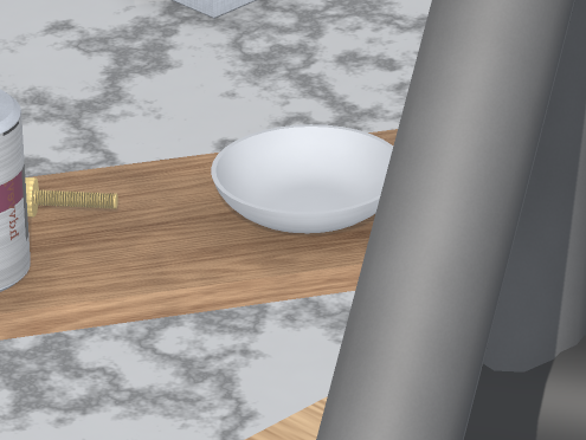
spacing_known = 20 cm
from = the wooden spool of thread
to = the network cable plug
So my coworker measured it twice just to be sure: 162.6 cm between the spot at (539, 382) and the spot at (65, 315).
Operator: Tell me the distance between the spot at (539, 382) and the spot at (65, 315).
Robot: 162.6 cm.
